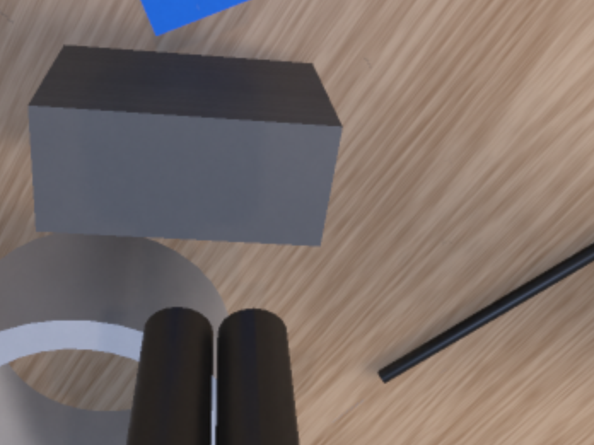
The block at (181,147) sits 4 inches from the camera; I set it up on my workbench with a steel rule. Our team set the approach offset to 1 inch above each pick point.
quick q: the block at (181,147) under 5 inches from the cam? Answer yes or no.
Yes
